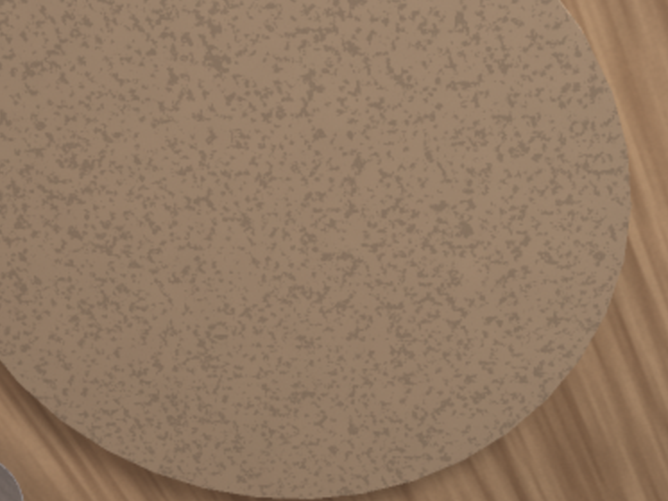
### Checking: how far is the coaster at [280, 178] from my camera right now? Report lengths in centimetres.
15.6

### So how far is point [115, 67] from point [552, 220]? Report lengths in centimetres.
6.7

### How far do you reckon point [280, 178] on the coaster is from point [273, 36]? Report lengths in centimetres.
2.1

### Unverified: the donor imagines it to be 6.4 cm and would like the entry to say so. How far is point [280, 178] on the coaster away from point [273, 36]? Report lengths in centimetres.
2.1

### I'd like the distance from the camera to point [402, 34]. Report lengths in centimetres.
14.5

